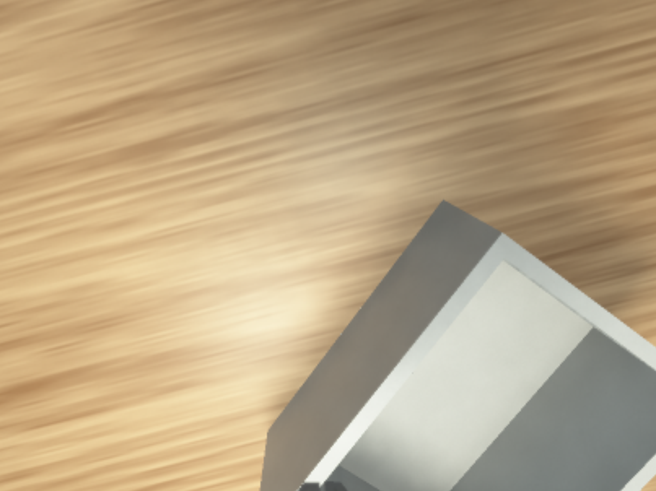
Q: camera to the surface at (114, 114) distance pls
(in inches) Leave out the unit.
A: 10
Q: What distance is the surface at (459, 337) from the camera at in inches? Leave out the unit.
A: 11
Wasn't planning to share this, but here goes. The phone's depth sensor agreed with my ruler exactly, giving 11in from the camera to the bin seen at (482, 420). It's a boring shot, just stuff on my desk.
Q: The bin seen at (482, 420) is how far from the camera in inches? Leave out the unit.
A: 11
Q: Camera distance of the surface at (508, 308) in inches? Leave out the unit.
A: 11
